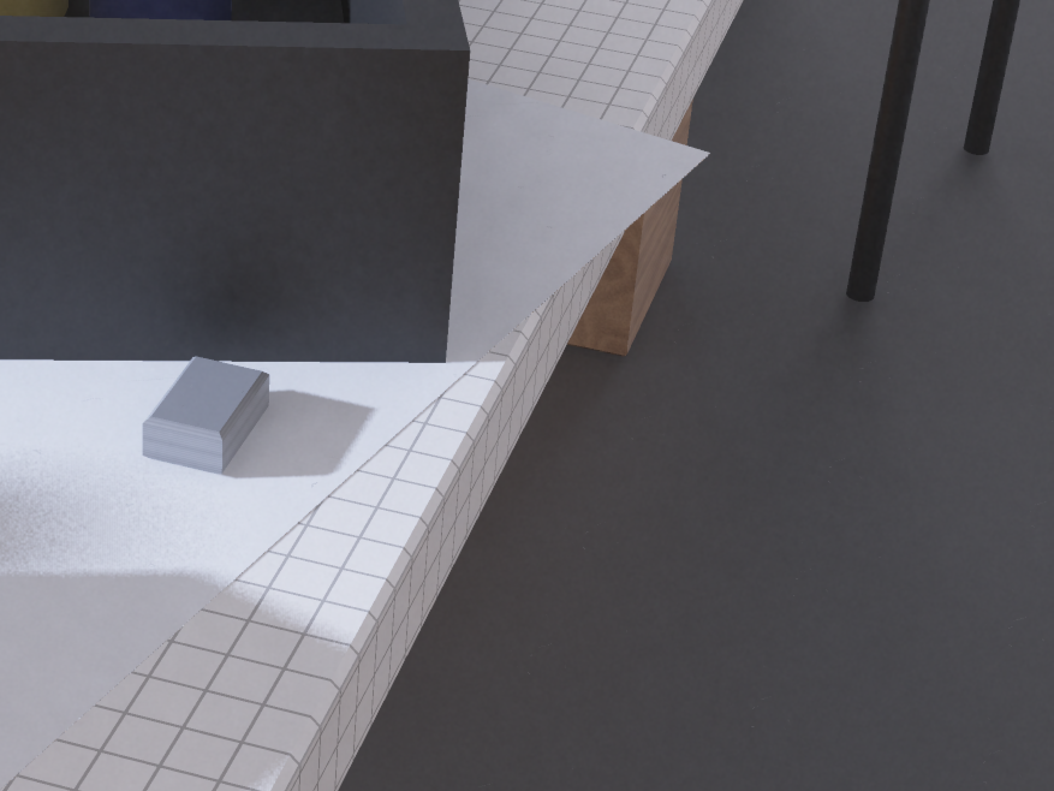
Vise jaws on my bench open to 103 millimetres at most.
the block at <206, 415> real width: 19 millimetres
